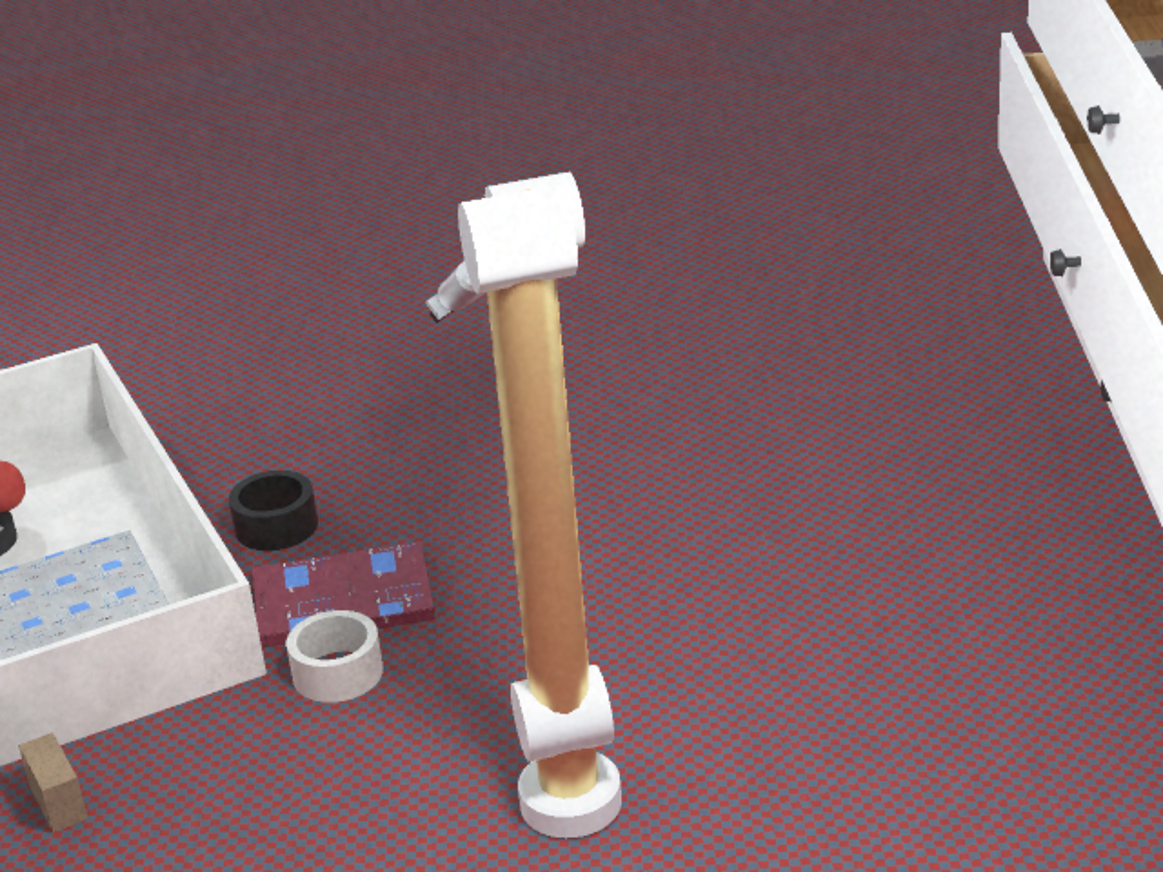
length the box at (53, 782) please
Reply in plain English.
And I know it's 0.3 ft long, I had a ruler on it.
I'll go with the given 0.3 ft.

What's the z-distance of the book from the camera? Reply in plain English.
It's 7.8 ft away.

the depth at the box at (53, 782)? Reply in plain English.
That's 6.8 ft.

